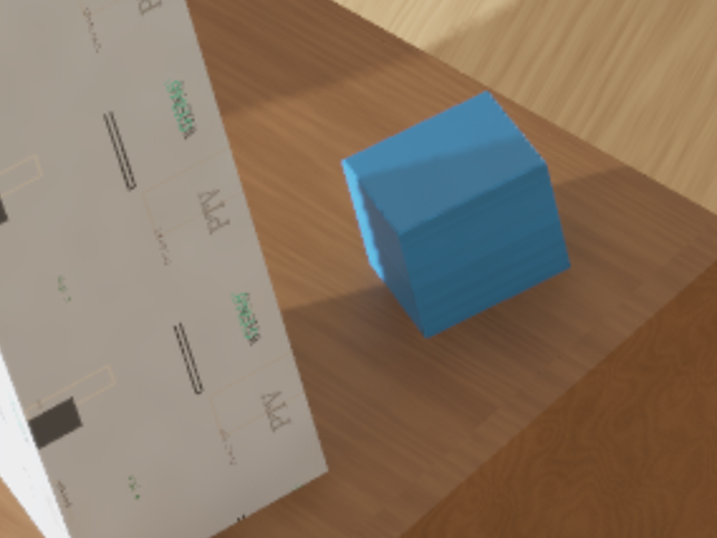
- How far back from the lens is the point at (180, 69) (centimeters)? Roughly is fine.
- 99 cm
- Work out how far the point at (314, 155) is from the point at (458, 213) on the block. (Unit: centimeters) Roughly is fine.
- 9 cm
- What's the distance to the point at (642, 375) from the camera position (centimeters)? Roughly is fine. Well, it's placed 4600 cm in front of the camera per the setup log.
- It looks closer to 112 cm, so I'd double-check that 4600 cm.
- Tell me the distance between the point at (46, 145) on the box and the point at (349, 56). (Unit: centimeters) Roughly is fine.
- 24 cm
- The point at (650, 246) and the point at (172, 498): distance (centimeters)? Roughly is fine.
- 15 cm
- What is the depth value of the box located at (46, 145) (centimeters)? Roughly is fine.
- 99 cm
